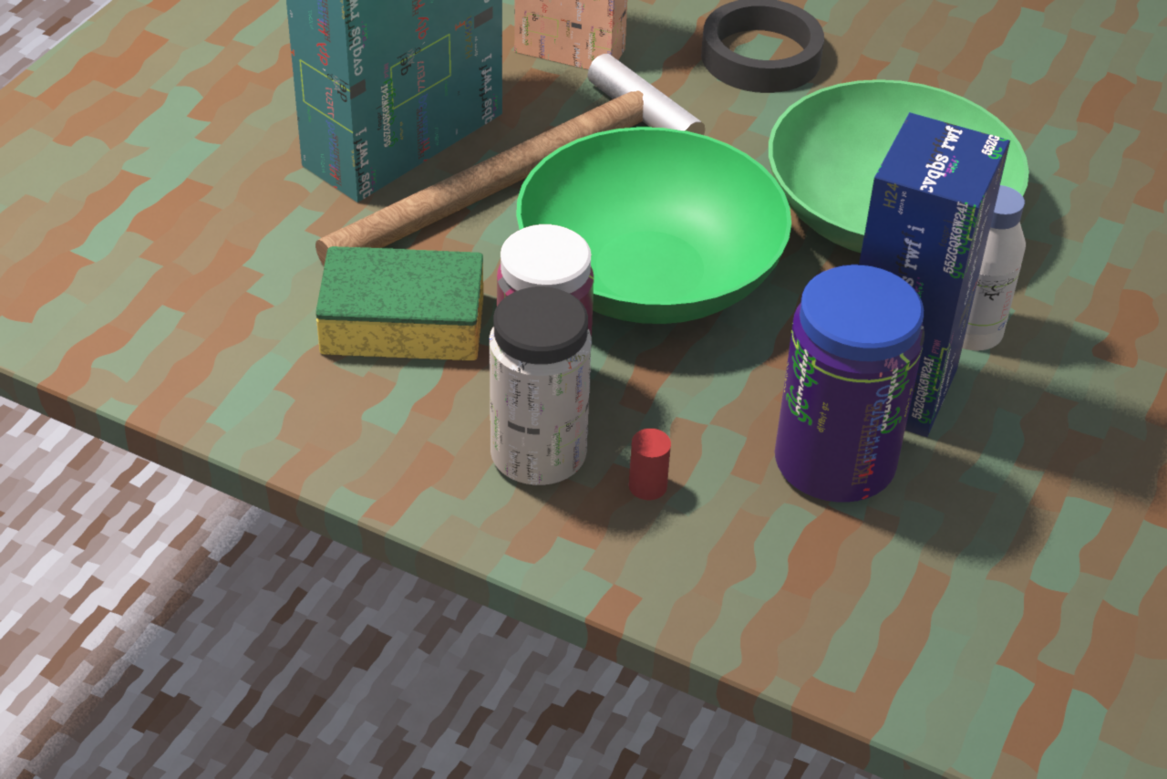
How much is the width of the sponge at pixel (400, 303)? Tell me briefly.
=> The sponge at pixel (400, 303) measures 3.1 in across.
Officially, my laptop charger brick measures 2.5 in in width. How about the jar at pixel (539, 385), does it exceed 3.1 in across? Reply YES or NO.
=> NO
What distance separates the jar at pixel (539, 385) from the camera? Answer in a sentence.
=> In camera coordinates, the jar at pixel (539, 385) has a depth of 45.9 in.
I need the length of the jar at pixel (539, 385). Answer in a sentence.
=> The overall length of the jar at pixel (539, 385) works out to 5.1 in.
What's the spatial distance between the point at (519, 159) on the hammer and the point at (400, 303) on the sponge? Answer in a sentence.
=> The straight-line distance between the point at (519, 159) on the hammer and the point at (400, 303) on the sponge is 7.6 in.
